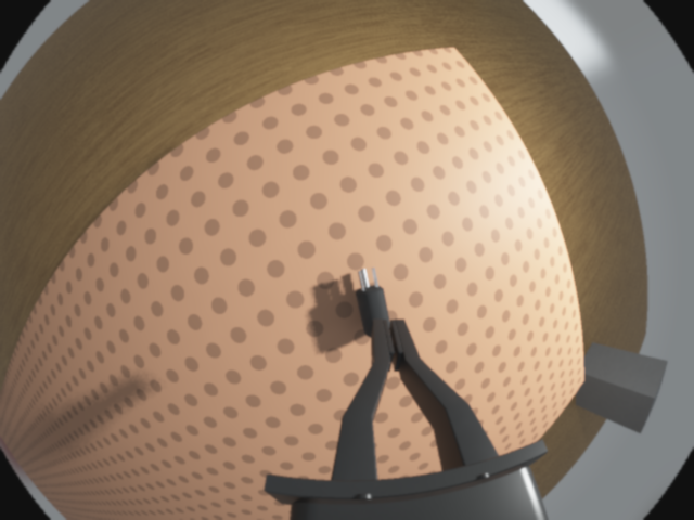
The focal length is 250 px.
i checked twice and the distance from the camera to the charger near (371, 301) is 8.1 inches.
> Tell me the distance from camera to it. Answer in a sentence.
Relative to the camera, the charger near (371, 301) sits at a depth of 8.1 inches.
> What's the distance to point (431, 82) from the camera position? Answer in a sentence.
The z-distance from the camera to point (431, 82) is 9.9 inches.
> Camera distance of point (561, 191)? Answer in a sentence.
Relative to the camera, point (561, 191) sits at a depth of 48.4 inches.
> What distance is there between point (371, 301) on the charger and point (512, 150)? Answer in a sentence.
A string stretched from point (371, 301) on the charger to point (512, 150) would measure 12 inches.
